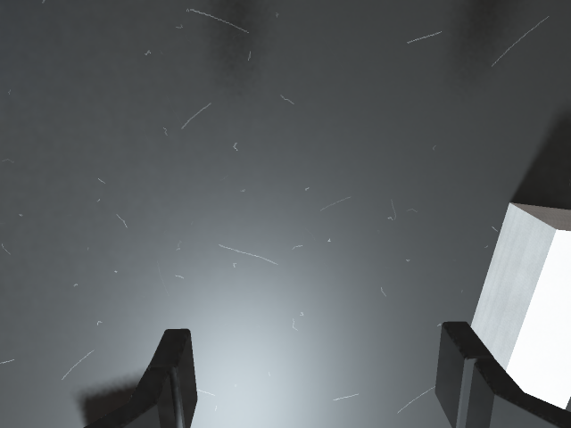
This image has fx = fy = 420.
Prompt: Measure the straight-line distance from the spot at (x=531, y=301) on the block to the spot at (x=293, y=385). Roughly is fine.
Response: About 12 cm

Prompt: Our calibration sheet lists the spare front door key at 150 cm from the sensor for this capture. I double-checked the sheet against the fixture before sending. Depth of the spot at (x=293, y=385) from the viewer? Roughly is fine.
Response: About 22 cm

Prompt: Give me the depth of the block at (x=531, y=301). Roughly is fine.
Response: About 17 cm

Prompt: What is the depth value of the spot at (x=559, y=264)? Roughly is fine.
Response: About 16 cm

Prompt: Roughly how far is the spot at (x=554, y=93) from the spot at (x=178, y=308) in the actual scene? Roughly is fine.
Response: About 20 cm

